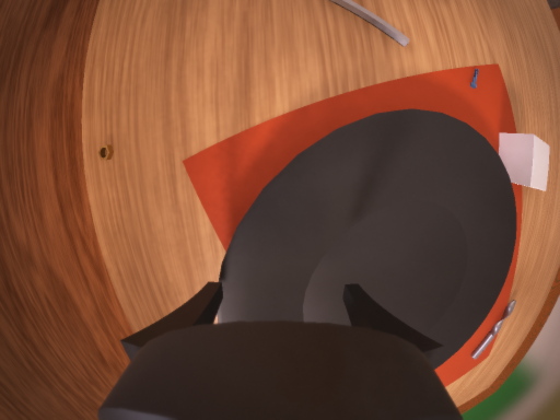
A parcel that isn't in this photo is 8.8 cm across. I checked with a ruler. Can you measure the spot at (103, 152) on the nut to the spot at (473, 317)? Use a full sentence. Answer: As the crow flies, the spot at (103, 152) on the nut to the spot at (473, 317) is 33.8 cm.
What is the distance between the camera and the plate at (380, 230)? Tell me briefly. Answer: The depth of the plate at (380, 230) is 12.7 cm.
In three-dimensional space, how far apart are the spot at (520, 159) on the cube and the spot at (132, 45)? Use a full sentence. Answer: The vector from the spot at (520, 159) on the cube to the spot at (132, 45) has a length of 28.8 cm.
